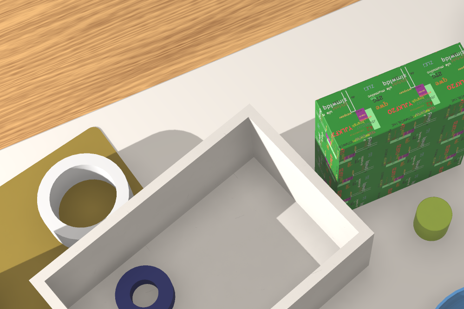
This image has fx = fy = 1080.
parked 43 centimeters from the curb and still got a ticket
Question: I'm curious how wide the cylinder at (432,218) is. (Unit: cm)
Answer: ~4 centimeters

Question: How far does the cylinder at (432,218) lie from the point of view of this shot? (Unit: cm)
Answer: ~121.6 centimeters

